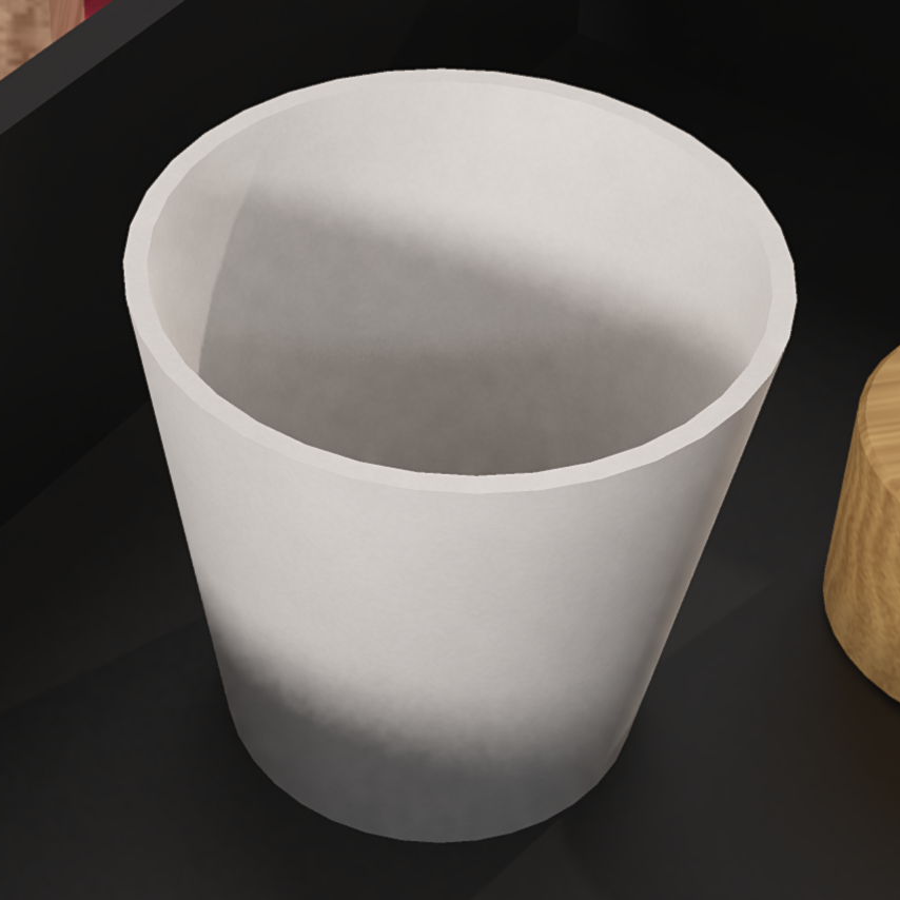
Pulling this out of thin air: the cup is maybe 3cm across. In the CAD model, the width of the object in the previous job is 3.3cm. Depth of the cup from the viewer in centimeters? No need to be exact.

Maybe 40cm.

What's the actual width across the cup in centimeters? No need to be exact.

8cm or so.

